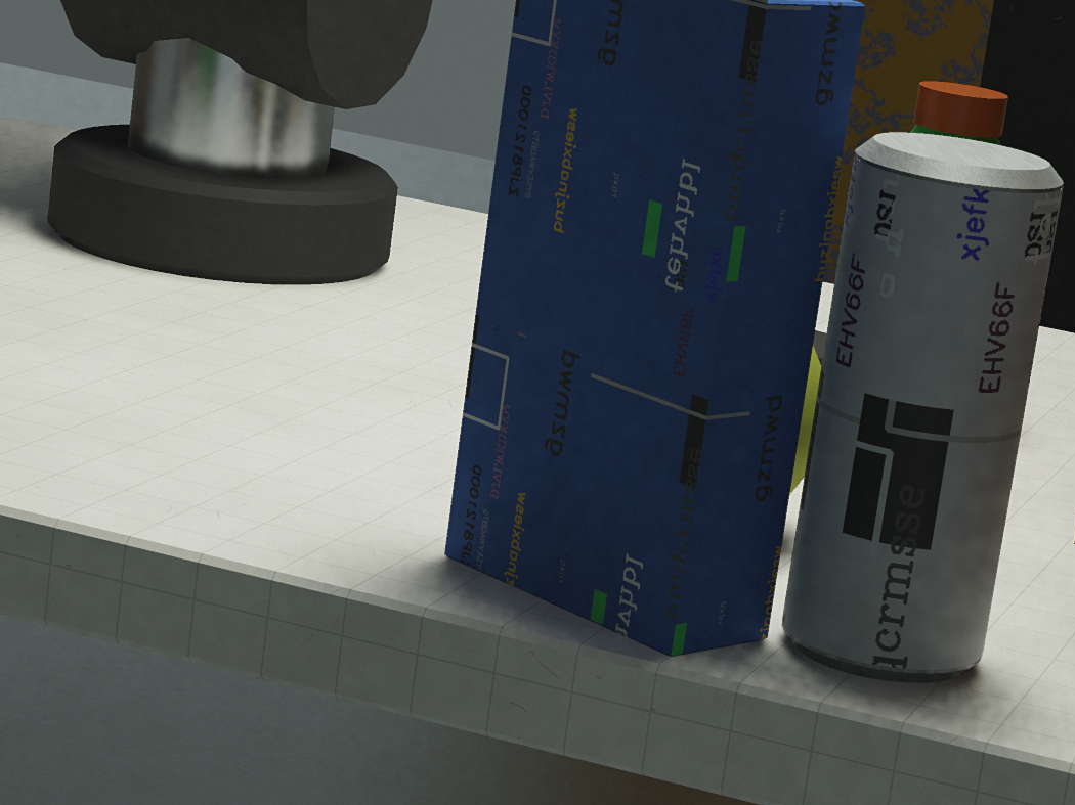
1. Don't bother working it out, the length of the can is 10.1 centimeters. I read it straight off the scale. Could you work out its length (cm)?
10.1 centimeters
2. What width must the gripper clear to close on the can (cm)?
3.8 centimeters
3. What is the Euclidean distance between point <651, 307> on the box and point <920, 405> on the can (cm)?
5.3 centimeters
